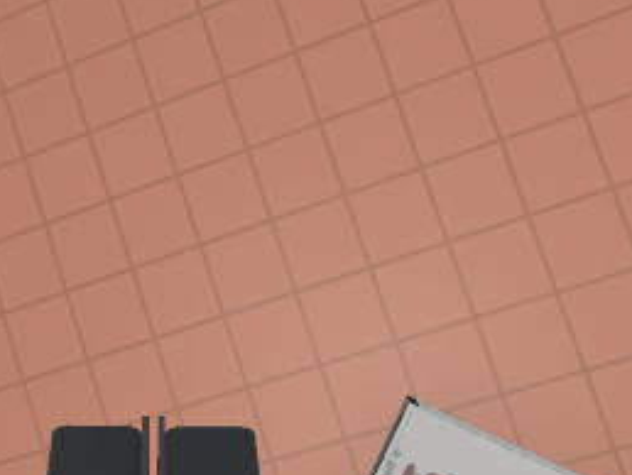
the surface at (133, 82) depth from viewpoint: 0.212 m
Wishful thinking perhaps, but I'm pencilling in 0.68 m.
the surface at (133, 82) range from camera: 0.212 m
